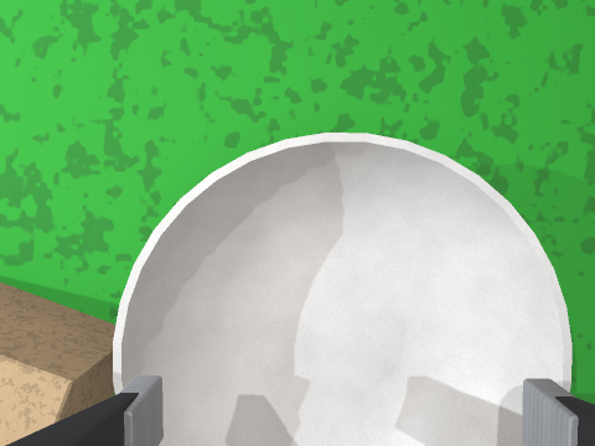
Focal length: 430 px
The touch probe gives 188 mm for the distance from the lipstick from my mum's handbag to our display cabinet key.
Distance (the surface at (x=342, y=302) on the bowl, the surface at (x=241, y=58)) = 115 mm
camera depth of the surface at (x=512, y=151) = 187 mm
